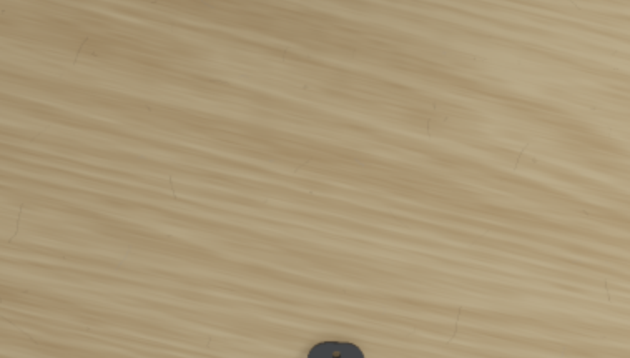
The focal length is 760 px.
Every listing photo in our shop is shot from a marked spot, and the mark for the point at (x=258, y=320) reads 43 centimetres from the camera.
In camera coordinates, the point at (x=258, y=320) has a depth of 43 centimetres.
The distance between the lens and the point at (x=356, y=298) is 42.9 centimetres.
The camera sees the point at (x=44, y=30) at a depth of 42.4 centimetres.
